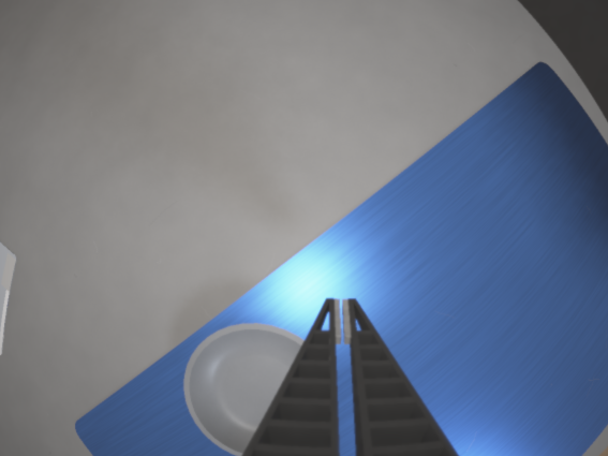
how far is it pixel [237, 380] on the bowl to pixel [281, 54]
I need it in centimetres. roughly 18.8 cm
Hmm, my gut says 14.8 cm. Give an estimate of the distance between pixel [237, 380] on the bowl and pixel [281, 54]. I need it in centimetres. roughly 18.8 cm
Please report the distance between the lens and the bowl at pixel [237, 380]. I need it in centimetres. roughly 15.2 cm
